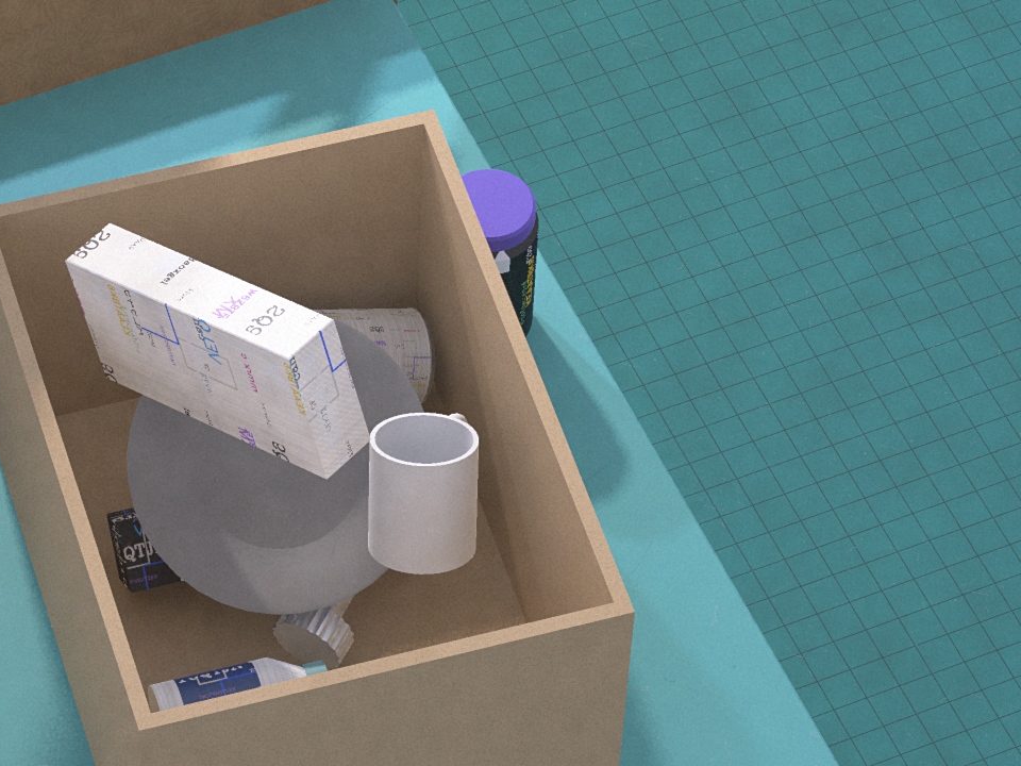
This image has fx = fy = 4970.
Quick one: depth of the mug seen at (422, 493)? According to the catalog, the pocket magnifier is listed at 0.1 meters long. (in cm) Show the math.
True size ≈ 10.1 cm
Edges: (422, 574), (424, 413)
Size in pixels = sqrt((424 - 422)^2 + (574 - 413)^2) = 161 px
Distance from the camera = focal length * true size / size in pixels = 4970 * 10.1 / 161 = 311.8 cm
